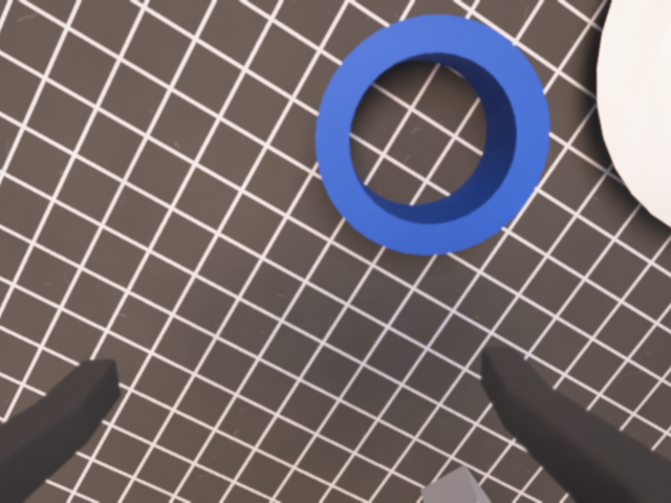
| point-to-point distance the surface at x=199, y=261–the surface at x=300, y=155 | 0.08 meters. |
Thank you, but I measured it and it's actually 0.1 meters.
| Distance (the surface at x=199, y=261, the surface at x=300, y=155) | 0.1 meters. |
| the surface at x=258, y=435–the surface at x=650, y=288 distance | 0.31 meters. |
